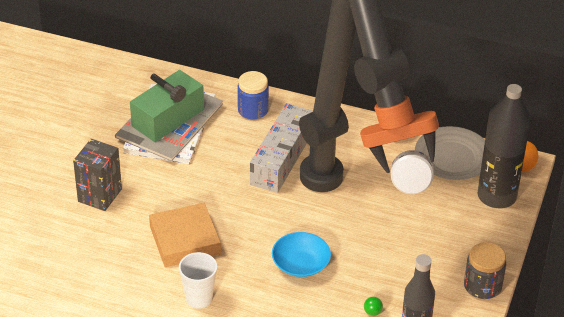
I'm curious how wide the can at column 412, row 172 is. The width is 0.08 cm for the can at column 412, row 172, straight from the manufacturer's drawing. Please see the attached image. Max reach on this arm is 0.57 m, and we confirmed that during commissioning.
0.08 cm can't be right. It looks like about 0.08 m.
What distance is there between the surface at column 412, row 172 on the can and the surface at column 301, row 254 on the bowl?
0.34 m
